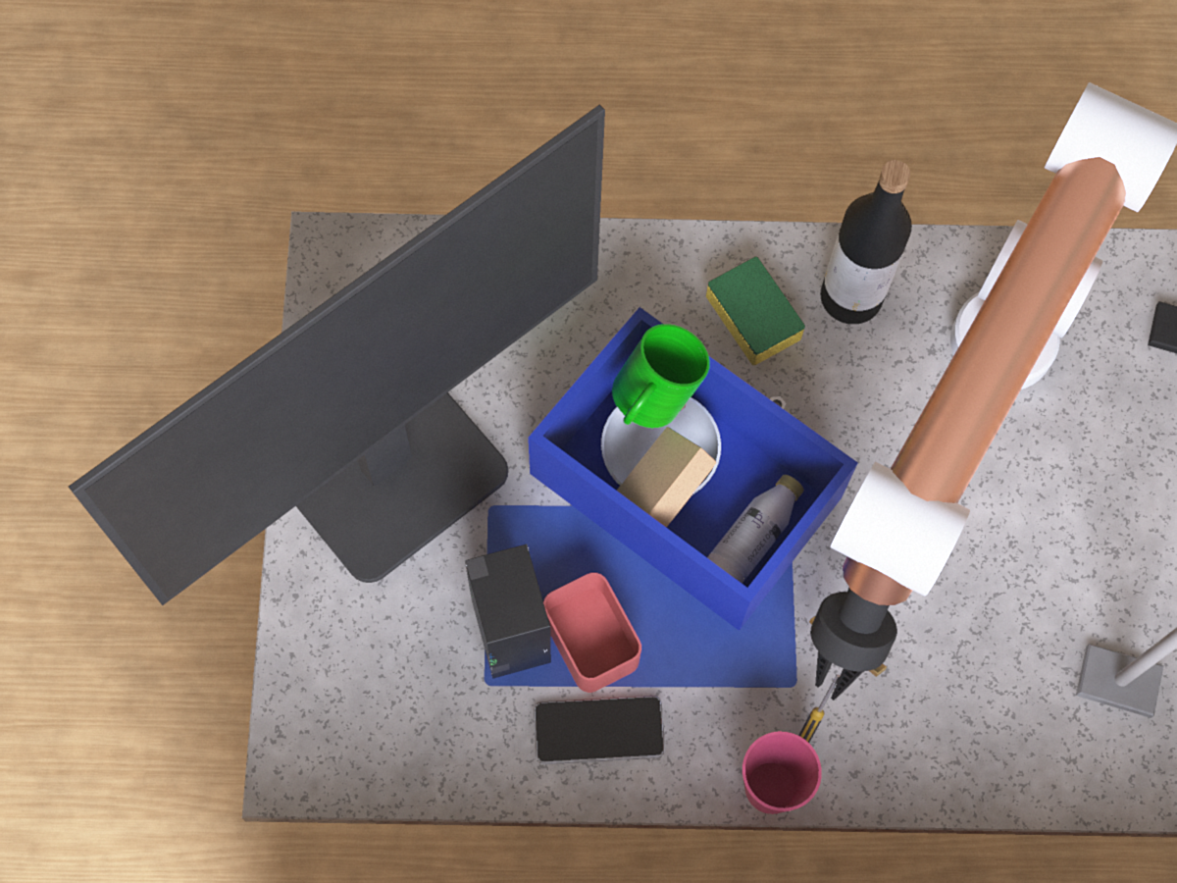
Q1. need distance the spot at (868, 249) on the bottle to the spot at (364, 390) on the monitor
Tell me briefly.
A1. About 1.9 feet, straight-line.

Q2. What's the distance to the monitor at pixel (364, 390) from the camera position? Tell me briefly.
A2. Approximately 5.8 feet.

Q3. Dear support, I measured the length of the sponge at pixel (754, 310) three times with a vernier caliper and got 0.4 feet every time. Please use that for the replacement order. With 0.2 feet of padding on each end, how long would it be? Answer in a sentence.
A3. Going by the figure you gave, it's 0.8 feet.

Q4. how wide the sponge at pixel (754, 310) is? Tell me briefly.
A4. 0.3 feet

